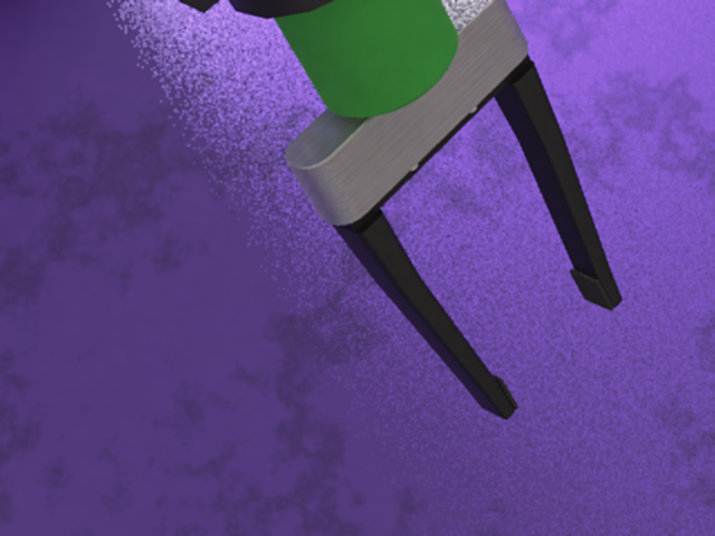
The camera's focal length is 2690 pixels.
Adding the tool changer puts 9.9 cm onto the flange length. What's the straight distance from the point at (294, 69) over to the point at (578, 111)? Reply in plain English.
My estimate is 16.2 cm.
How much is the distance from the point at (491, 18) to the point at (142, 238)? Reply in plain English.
Around 50.3 cm.
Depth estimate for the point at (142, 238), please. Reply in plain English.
Estimated at 149.6 cm.
